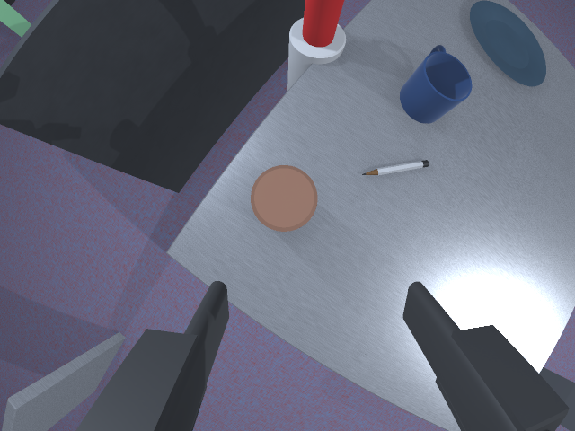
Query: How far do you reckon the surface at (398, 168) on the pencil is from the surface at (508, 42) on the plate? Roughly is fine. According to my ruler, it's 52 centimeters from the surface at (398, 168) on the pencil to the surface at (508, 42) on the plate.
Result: 52 centimeters
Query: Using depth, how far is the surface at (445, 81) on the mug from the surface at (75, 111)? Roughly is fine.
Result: approx. 80 centimeters
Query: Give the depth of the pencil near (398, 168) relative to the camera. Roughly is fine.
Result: approx. 49 centimeters
